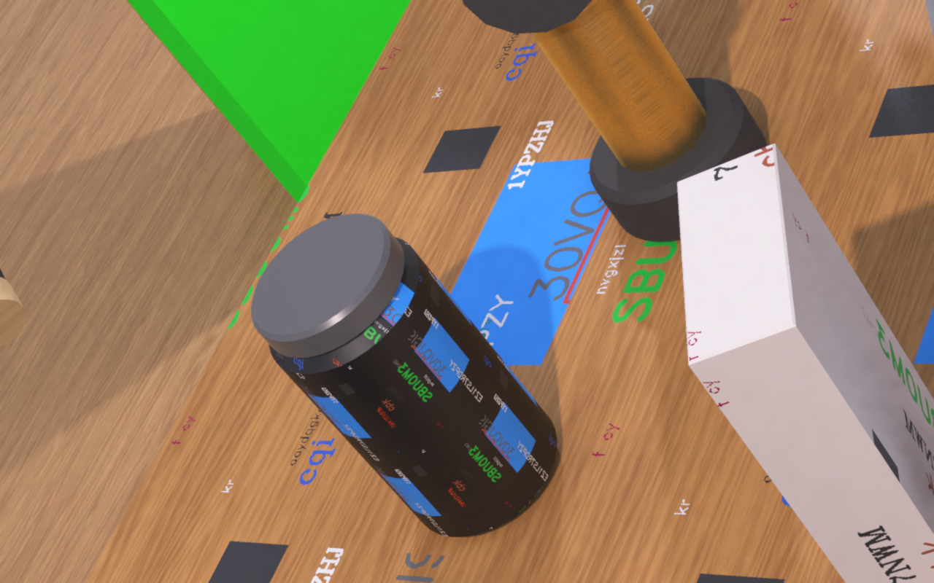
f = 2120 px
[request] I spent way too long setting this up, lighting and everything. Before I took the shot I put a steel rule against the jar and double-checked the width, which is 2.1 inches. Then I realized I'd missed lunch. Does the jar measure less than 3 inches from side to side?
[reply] Yes
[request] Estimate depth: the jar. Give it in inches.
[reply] 25.1 inches
